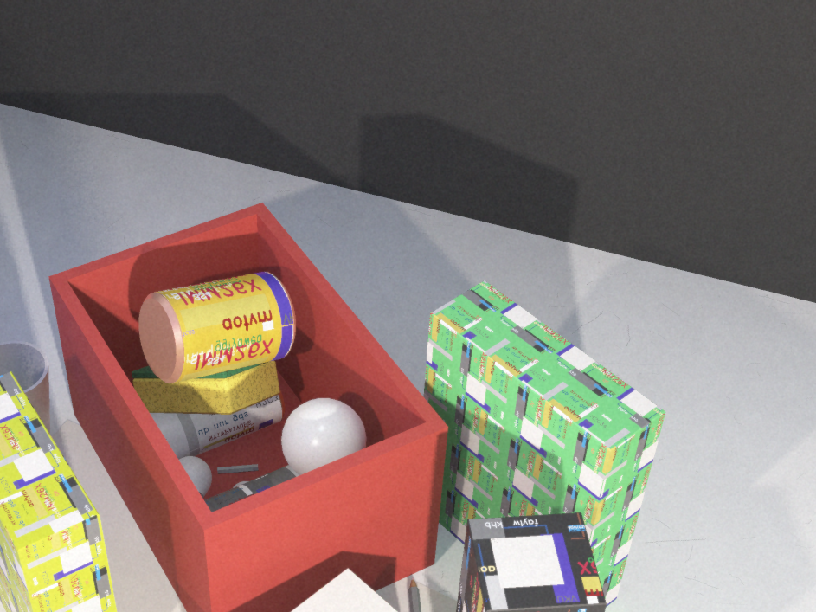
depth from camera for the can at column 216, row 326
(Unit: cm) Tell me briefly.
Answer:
The camera is 108.4 cm from the can at column 216, row 326.
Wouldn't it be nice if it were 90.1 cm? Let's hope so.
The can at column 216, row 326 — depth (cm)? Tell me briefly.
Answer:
I'd say 108.4 cm.
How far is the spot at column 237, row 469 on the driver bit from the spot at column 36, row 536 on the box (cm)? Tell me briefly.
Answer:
That's roughly 32.1 cm.
